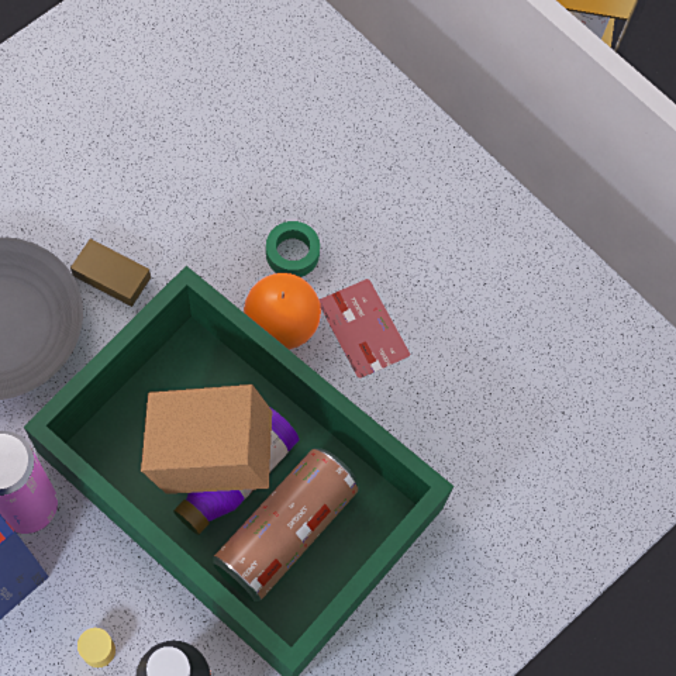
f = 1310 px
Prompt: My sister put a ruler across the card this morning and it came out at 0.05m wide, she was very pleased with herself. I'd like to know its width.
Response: 0.05m

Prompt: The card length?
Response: 0.08m

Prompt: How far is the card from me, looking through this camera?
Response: 1.14m

